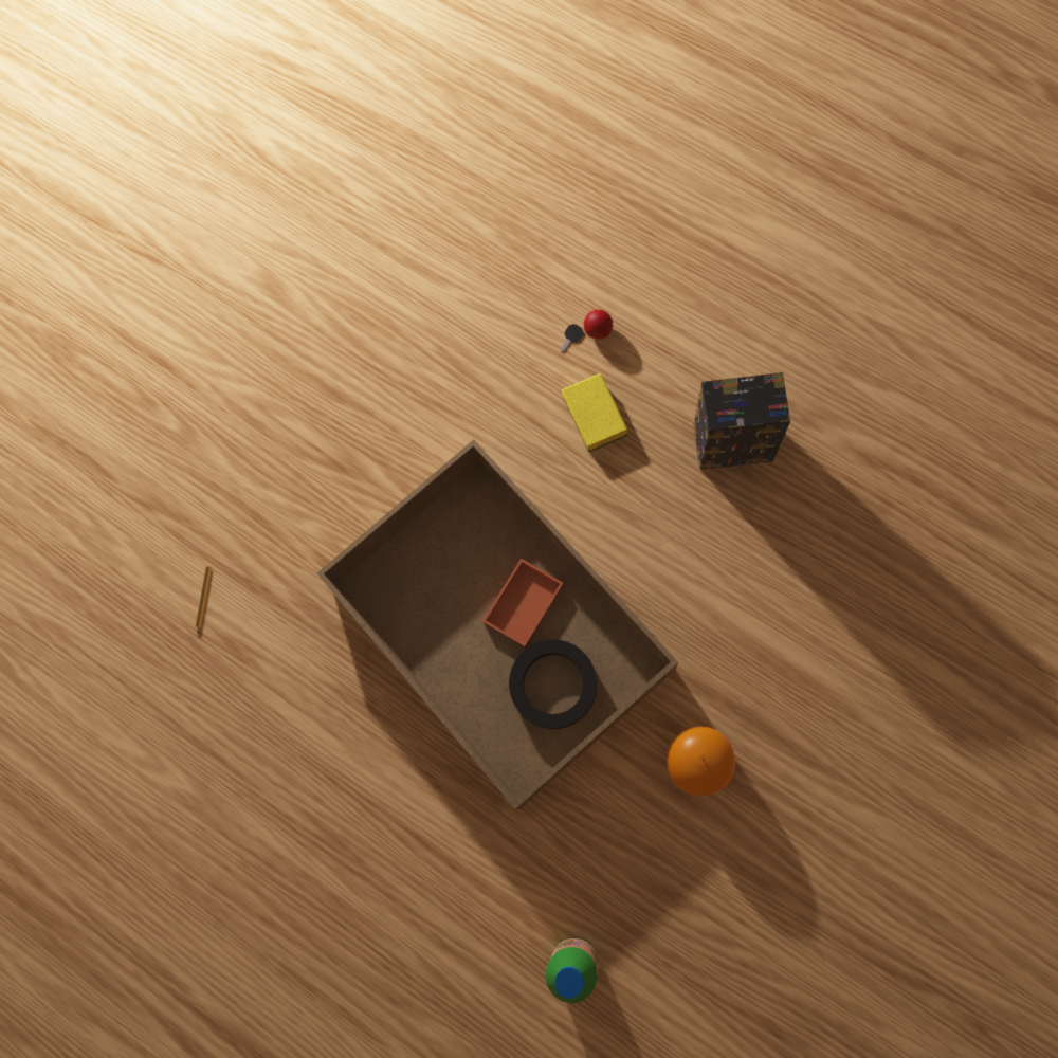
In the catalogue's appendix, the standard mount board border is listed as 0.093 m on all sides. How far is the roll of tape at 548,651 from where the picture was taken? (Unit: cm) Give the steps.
Physical size ≈ 10.6 cm
Endpoints: (515, 703), (591, 665)
Size in the image = √((591 - 515)² + (703 - 665)²) = 85 px
Focal length ≈ 1170 px
Distance from the camera = focal length · physical size / size in the image = 1170 · 10.6 / 85 = 145.9 cm
